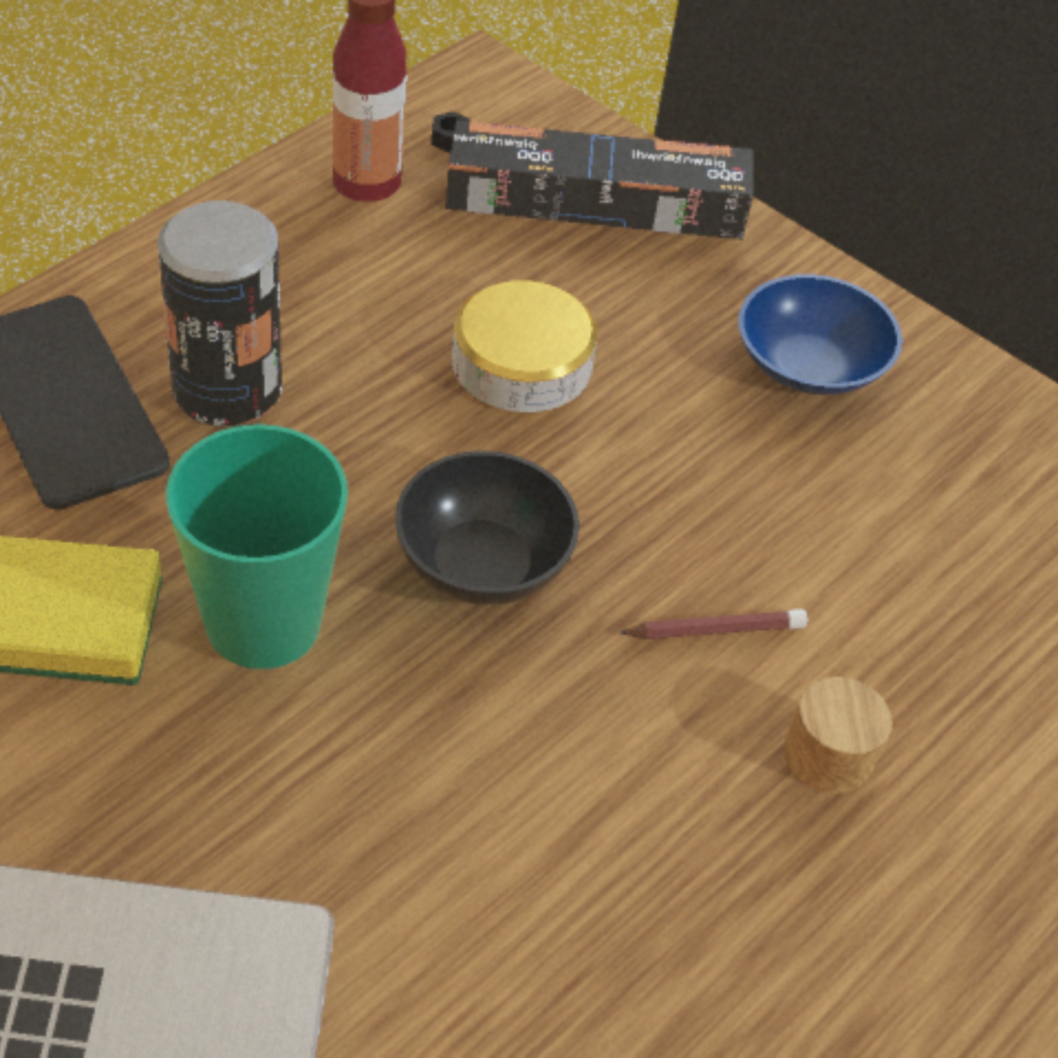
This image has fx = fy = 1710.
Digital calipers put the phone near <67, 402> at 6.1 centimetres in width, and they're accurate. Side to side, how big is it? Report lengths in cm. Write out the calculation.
True span ≈ 6.1 cm (from the question)
Answer: 6.1 cm
